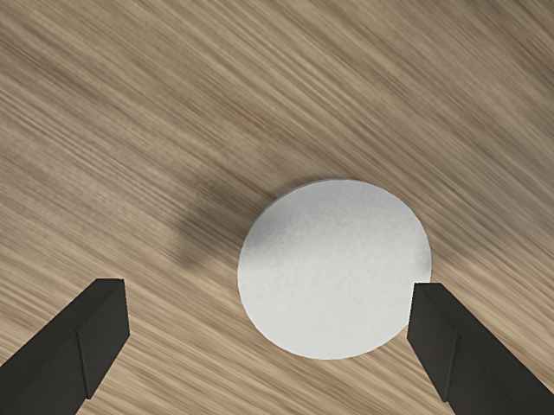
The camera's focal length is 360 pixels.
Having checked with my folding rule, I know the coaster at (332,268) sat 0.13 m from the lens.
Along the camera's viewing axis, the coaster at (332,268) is 0.13 m out.
